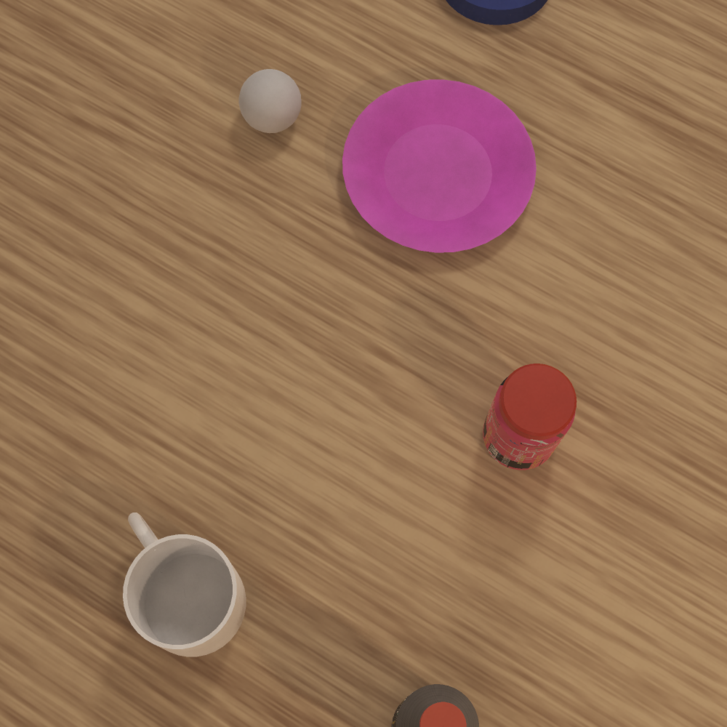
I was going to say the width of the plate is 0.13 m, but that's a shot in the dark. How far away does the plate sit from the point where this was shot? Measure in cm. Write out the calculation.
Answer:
Real span ≈ 17.3 cm
Opposite edges: (343, 170), (535, 162)
Span in pixels = sqrt((535 - 343)^2 + (170 - 162)^2) = 192 px
Focal length ≈ 1140 px
Depth = focal length * real span / span in pixels = 1140 * 17.3 / 192 = 102.7 cm
